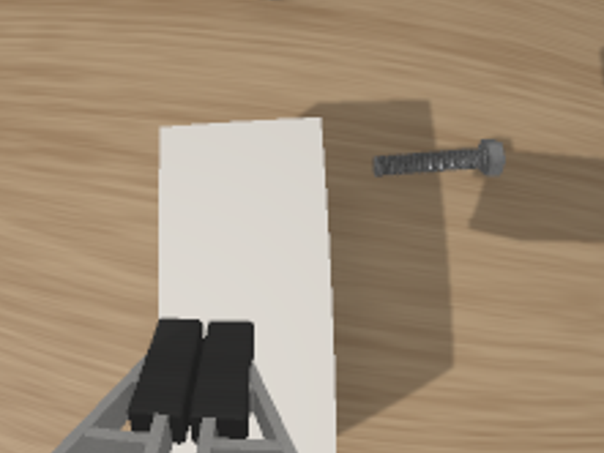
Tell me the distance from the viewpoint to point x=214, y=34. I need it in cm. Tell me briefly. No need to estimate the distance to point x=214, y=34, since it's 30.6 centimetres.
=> 30.6 centimetres.
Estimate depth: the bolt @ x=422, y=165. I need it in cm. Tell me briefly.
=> Depth: 27.7 centimetres.
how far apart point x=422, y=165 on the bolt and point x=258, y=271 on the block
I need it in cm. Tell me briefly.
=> Straight line: 13.5 centimetres.
